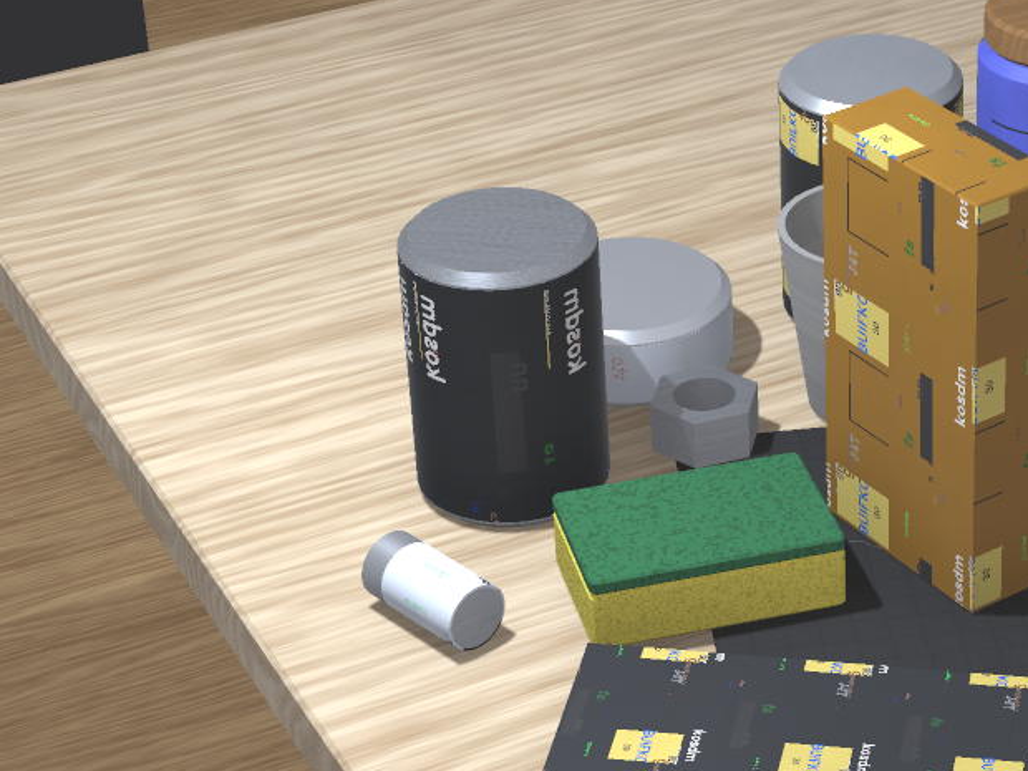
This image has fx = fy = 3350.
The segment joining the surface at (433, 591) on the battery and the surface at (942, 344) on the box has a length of 20.1cm.
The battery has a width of 2.5cm.
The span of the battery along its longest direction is 5.6cm.
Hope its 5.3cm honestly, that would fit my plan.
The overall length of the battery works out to 5.6cm.
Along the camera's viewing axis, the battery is 118.8cm out.
